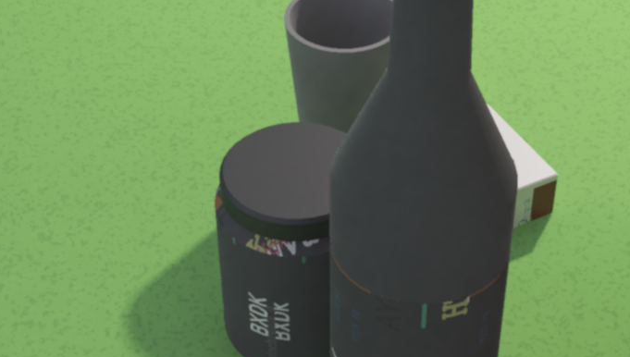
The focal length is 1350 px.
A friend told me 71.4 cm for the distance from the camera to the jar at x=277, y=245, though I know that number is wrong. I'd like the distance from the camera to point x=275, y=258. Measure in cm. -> That's 64.6 cm.
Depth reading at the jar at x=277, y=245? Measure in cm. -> The camera is 64.5 cm from the jar at x=277, y=245.
